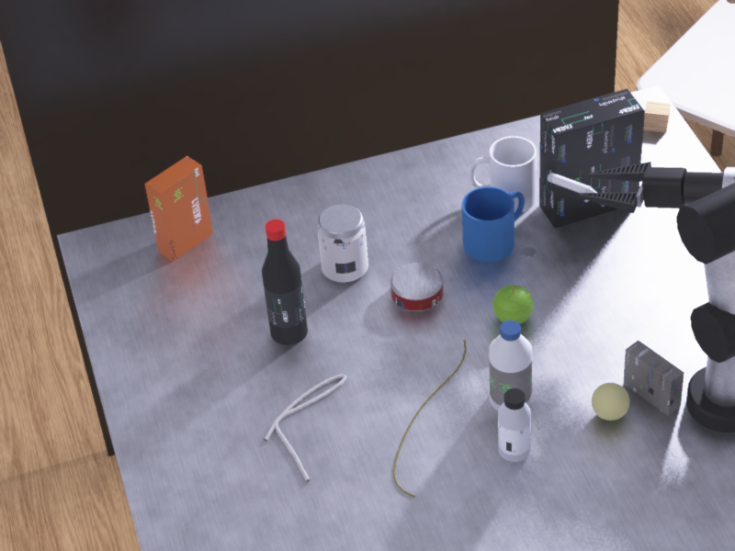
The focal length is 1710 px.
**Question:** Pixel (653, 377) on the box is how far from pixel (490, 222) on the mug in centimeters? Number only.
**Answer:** 40

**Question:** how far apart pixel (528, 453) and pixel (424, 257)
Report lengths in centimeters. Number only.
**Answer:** 45

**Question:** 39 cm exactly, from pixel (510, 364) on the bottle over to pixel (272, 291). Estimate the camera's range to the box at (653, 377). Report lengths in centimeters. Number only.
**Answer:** 253

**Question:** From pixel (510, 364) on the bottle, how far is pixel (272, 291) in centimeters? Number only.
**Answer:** 39

